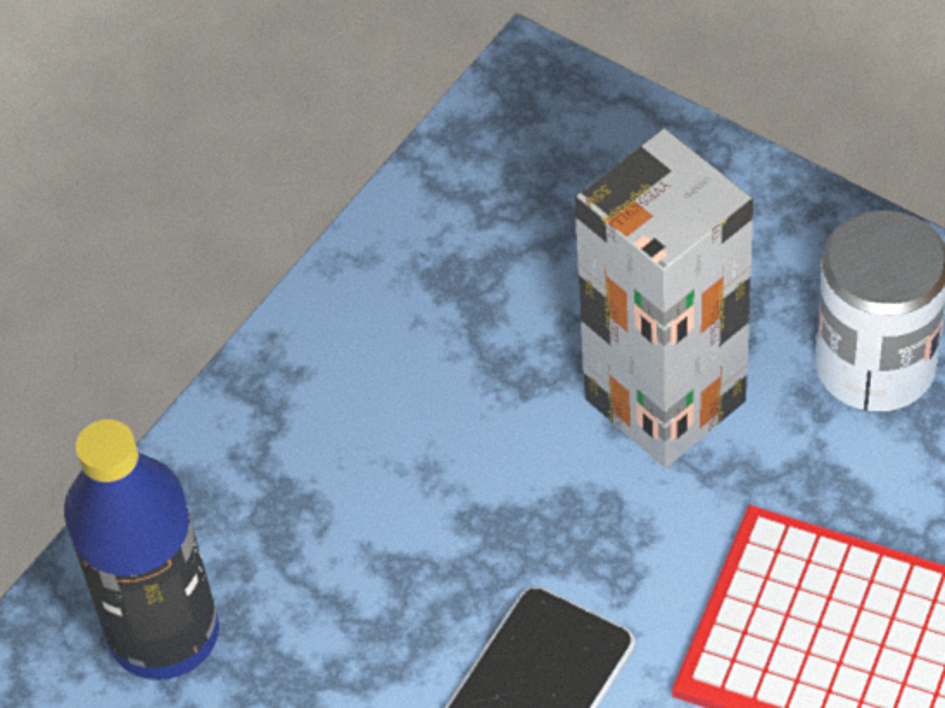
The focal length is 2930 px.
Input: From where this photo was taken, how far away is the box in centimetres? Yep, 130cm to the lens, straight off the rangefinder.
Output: 130cm
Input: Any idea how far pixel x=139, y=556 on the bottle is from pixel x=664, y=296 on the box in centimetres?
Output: 26cm
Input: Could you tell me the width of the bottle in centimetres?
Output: 5cm
